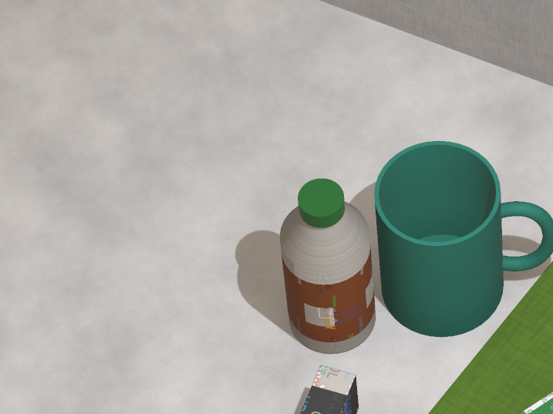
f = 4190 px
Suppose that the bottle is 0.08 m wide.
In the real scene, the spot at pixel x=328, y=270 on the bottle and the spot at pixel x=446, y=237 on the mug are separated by 0.21 m, point to point.
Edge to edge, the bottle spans 0.08 m.
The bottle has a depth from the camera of 3.78 m.
